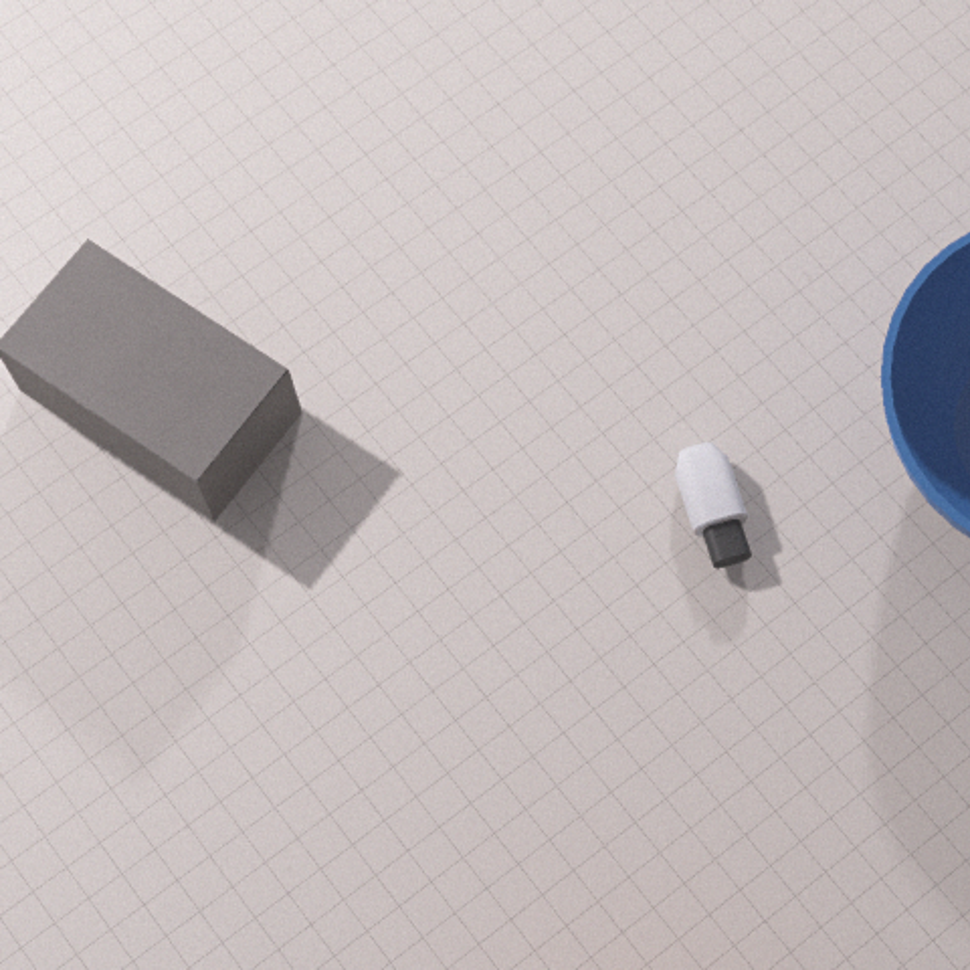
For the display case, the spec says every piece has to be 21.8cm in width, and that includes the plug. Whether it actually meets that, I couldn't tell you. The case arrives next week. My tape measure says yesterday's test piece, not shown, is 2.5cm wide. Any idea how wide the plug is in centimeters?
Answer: 1.7cm
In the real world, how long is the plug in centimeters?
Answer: 3.9cm
